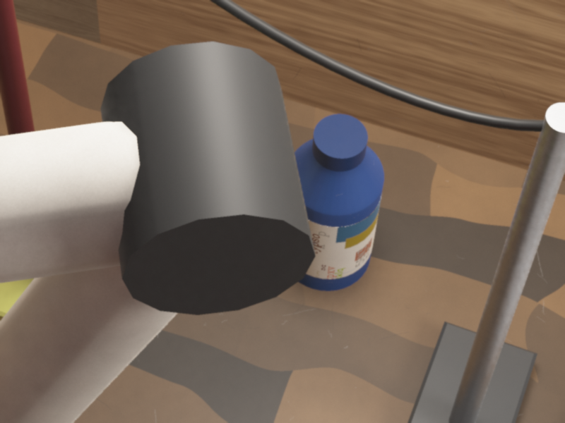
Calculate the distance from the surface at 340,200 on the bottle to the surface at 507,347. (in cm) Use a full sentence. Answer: Going straight from the surface at 340,200 on the bottle to the surface at 507,347 covers 14 cm.
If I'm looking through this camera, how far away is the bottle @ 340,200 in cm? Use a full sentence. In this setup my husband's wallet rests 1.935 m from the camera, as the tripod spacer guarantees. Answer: Seen from the camera, the bottle @ 340,200 lies at a depth of 85.5 cm.
